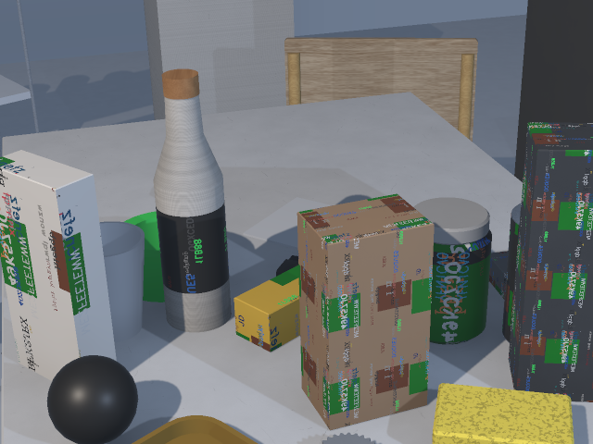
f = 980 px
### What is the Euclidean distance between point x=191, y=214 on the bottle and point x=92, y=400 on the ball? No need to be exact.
8 inches

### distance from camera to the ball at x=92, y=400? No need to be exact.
28 inches

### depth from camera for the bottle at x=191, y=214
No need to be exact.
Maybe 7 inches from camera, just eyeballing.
33 inches

